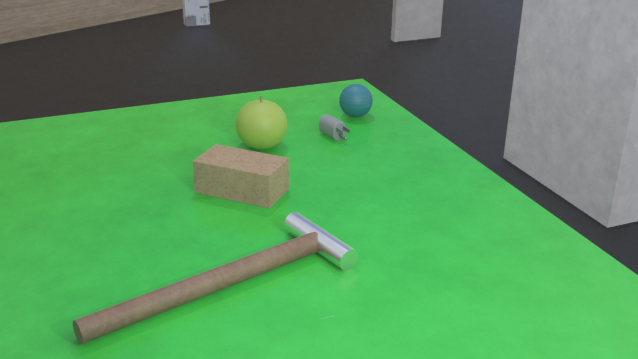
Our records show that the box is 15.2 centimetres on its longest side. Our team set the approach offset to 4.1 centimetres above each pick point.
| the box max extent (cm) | 15.2 |
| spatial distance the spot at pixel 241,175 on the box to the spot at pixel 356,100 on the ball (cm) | 39.2 |
